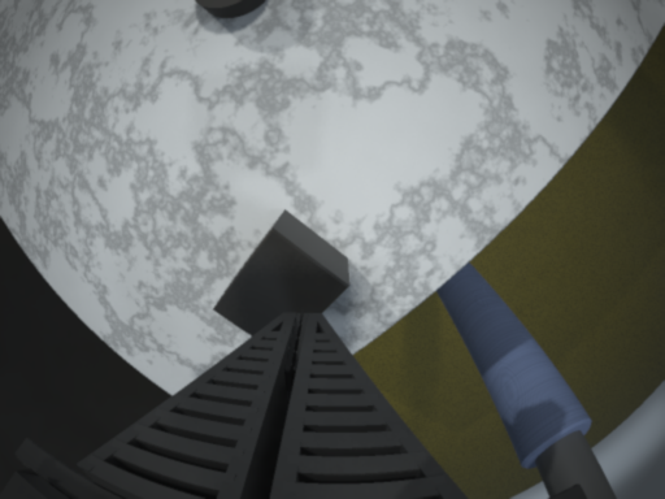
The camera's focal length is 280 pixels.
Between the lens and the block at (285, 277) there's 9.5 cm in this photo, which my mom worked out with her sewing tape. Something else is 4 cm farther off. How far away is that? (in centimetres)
13.5 cm
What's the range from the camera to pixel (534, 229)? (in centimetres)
81 cm
